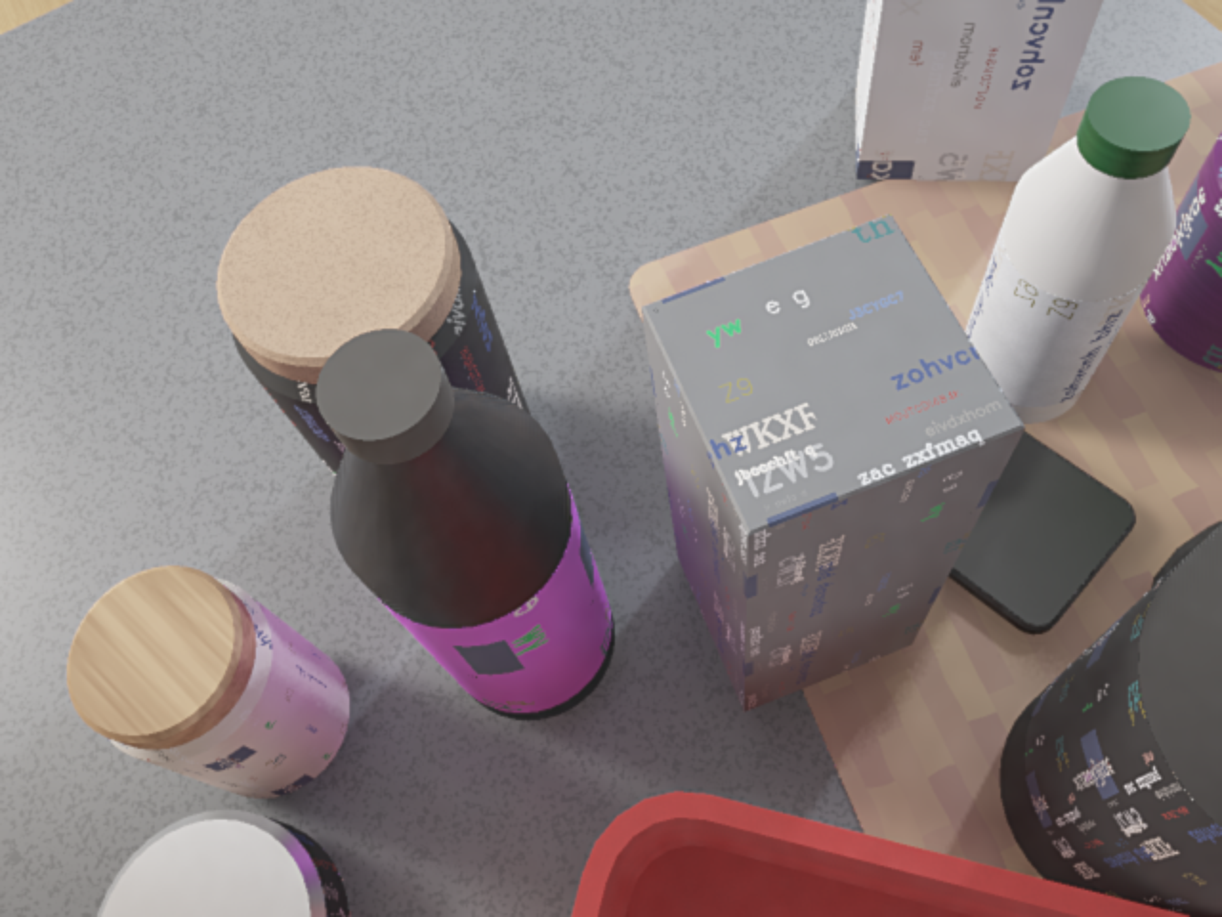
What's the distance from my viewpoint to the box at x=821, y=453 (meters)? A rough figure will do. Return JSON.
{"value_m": 0.26}
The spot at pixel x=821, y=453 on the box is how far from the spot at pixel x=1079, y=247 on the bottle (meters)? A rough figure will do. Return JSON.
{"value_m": 0.16}
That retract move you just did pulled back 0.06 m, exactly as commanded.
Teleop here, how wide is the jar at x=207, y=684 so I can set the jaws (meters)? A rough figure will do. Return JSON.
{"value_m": 0.06}
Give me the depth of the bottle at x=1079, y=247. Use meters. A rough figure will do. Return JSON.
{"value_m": 0.36}
